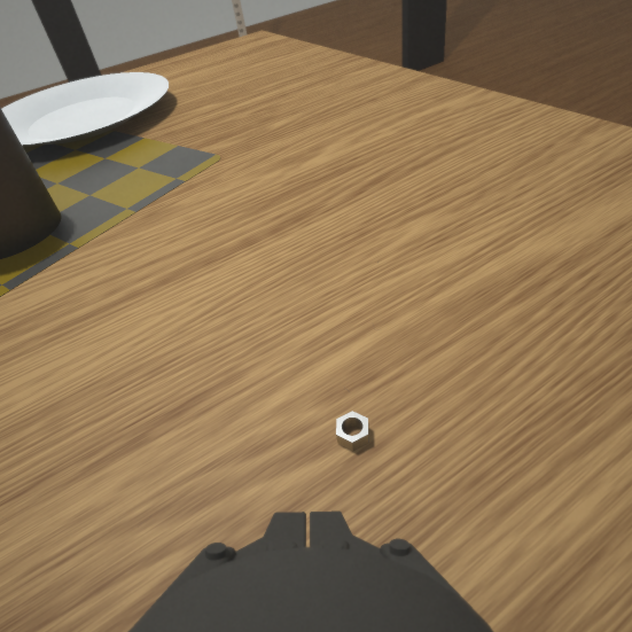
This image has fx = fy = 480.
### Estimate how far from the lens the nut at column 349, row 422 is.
Close to 19.8 centimetres.

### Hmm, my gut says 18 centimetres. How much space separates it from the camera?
Looks like 19.8 centimetres.

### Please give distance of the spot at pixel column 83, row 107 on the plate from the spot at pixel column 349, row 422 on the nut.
Roughly 54.5 centimetres.

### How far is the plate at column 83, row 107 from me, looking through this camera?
About 55.8 centimetres.

